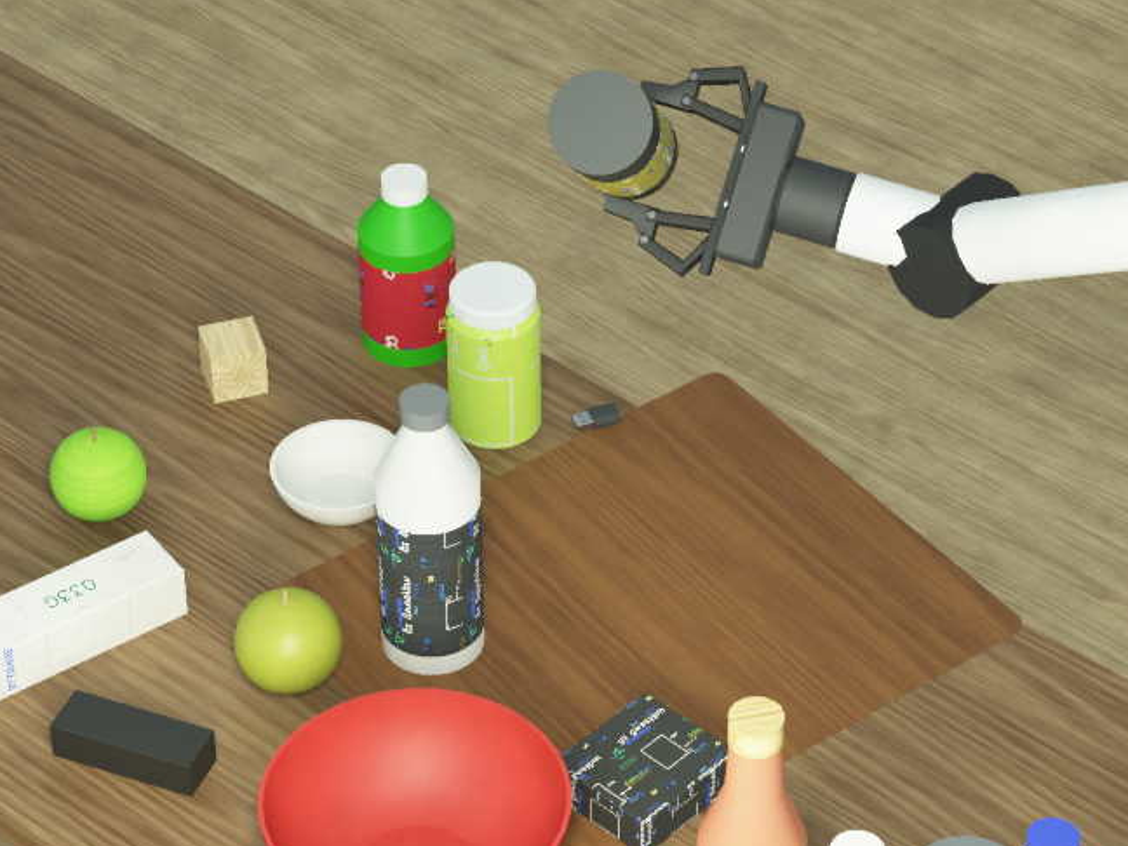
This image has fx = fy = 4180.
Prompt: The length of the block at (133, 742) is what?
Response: 0.1 metres

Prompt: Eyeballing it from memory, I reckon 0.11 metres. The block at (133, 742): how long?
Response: 0.1 metres

